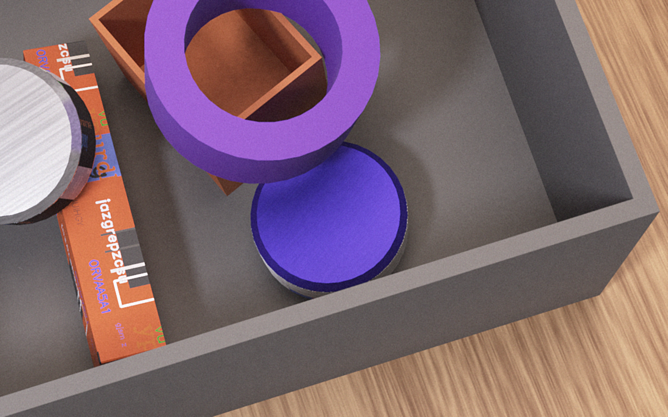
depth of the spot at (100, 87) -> Roughly 70 centimeters.
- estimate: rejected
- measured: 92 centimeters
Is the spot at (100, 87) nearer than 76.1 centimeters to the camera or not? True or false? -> False
